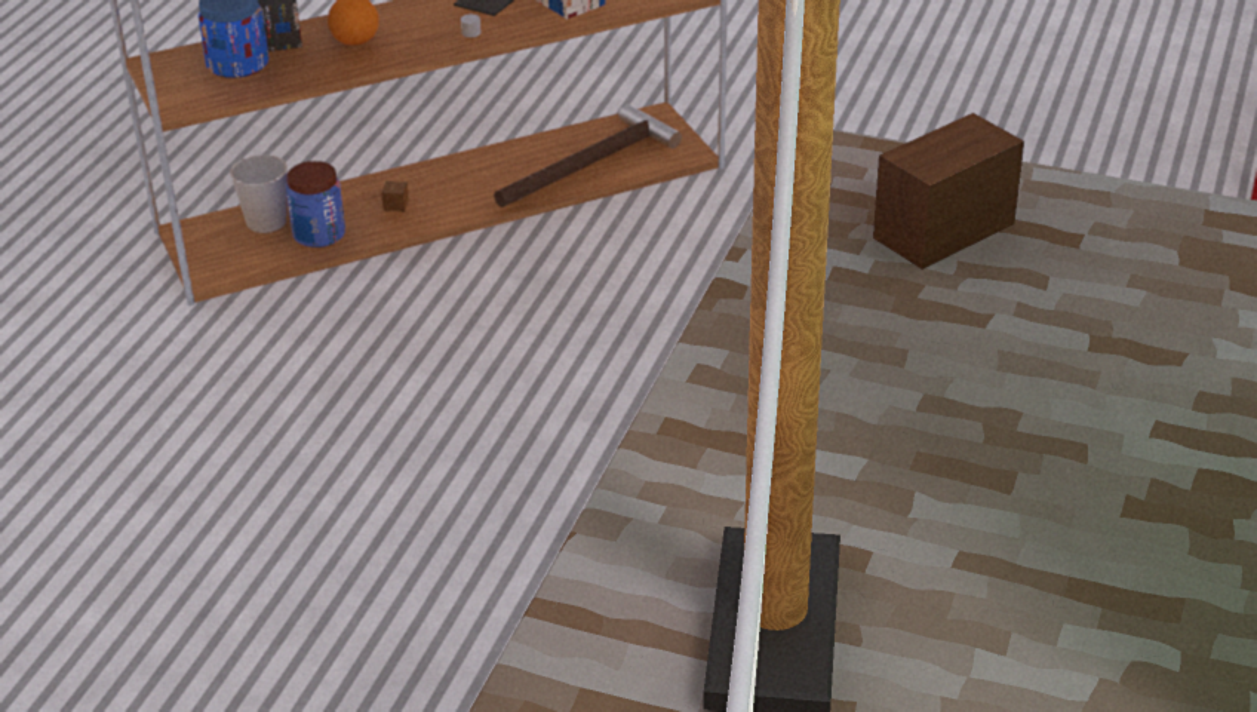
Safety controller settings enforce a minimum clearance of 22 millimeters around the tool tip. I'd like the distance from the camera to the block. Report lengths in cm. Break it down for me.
True span ≈ 8.8 cm
Edge pixels: (875, 223), (1022, 156)
Apparent span = √((1022 − 875)² + (223 − 156)²) = 162 px
Focal length ≈ 1980 px
Distance from the camera = focal length × true span ÷ apparent span = 1980 × 8.8 ÷ 162 = 107.6 cm
